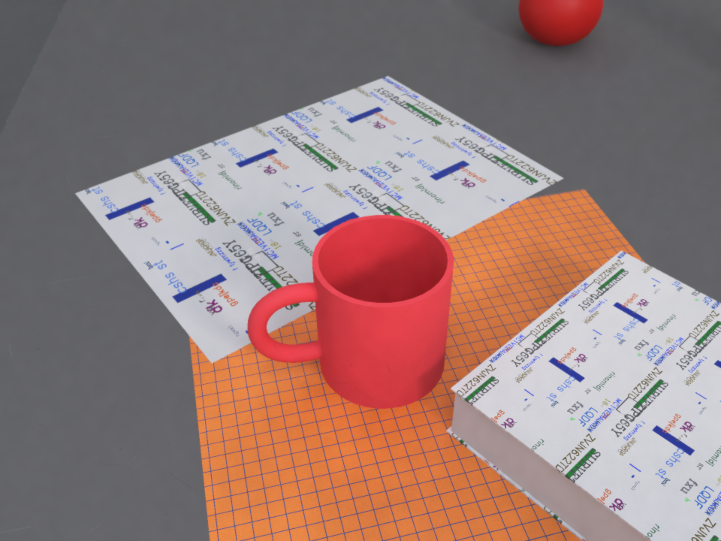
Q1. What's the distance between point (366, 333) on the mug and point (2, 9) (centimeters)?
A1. Just about 330 centimeters.

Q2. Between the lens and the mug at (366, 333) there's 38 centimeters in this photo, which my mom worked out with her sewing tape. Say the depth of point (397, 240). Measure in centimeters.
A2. That's 43 centimeters.

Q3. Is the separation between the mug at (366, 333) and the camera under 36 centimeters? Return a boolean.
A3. False

